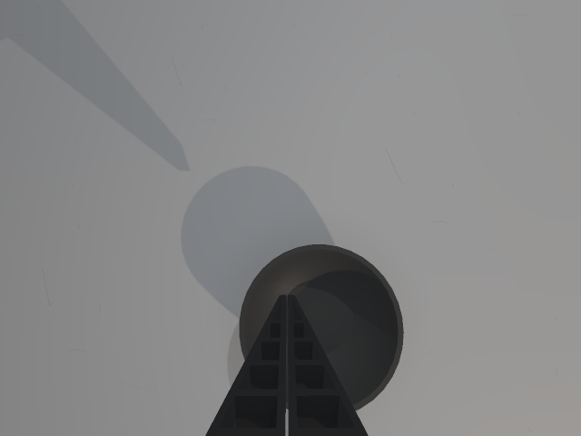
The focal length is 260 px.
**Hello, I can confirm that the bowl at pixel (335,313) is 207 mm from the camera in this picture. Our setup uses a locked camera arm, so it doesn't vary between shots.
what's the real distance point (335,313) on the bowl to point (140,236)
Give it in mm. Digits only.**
178

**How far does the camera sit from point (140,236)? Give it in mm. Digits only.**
227

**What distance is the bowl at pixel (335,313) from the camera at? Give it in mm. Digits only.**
207

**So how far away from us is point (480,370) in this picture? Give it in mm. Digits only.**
201

